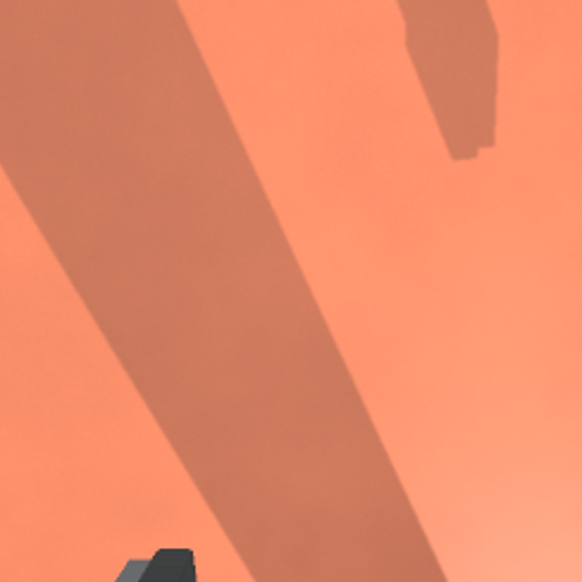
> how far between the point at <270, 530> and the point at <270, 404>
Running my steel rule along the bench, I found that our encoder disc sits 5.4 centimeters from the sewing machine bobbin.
4.1 centimeters
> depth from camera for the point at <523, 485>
19.6 centimeters
